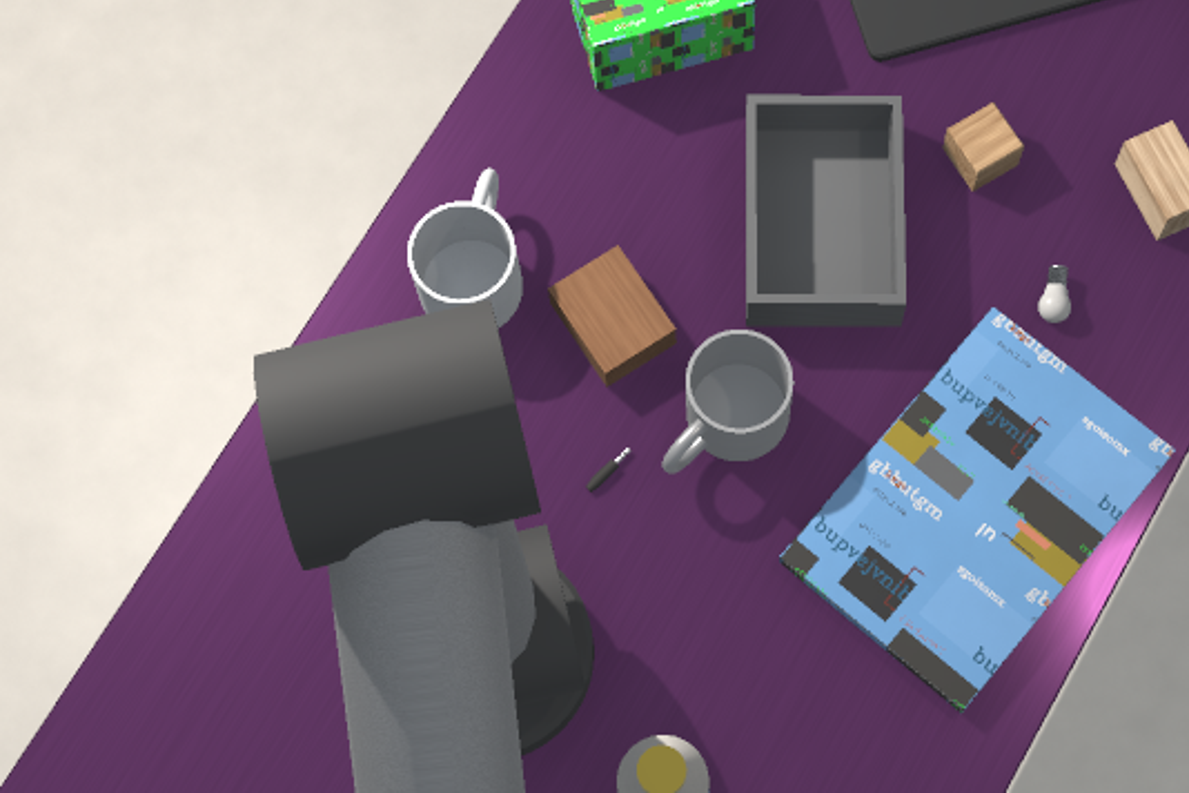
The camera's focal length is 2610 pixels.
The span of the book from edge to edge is 0.16 m.
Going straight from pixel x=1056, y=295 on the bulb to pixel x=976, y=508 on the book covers 0.16 m.
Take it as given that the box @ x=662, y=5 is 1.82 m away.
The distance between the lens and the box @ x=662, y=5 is 1.82 m.
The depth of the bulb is 1.81 m.
